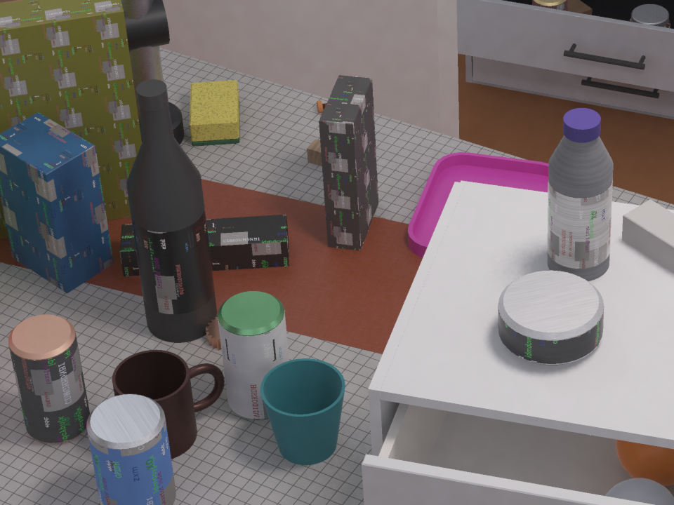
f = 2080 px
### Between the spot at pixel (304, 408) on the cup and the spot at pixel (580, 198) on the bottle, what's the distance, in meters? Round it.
0.5

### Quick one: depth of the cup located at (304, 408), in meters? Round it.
2.1

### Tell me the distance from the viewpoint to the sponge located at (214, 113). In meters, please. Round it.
2.5

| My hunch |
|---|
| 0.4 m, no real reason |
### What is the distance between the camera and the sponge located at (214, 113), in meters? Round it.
2.5

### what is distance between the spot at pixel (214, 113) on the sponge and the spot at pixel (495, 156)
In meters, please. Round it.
0.3

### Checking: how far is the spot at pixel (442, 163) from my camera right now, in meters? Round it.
2.4

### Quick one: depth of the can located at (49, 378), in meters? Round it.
2

